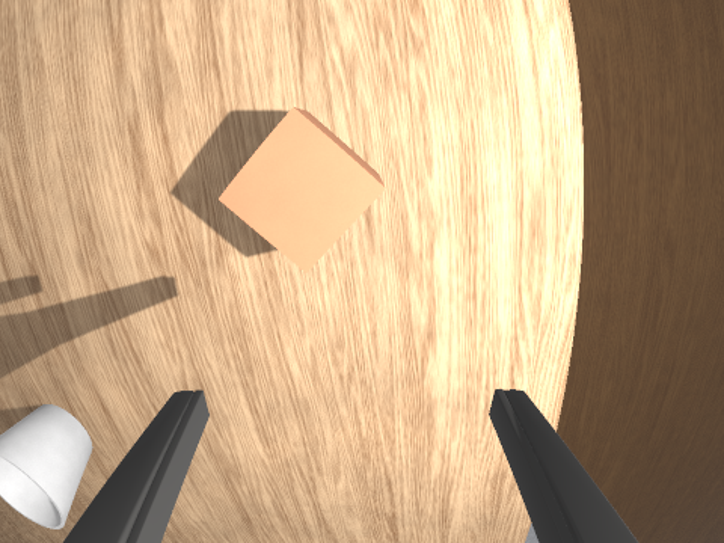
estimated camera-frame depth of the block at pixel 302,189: 158mm
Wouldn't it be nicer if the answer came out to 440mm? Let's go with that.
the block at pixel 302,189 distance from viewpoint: 158mm
